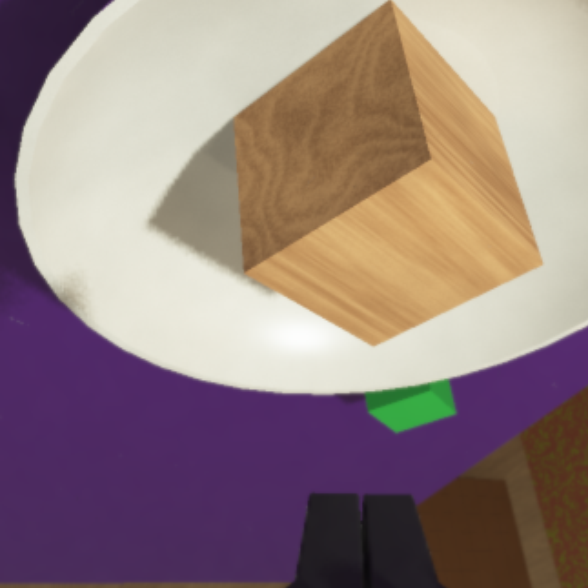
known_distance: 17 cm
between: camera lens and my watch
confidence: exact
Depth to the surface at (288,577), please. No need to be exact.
69 cm.
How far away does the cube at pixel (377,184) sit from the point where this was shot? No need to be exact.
18 cm.
